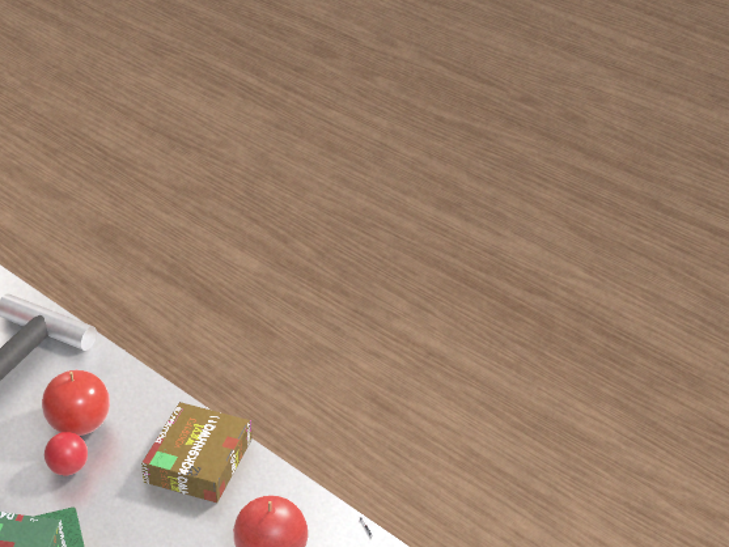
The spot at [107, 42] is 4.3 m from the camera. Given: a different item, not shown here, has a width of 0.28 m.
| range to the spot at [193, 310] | 3.221 m |
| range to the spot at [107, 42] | 4.3 m |
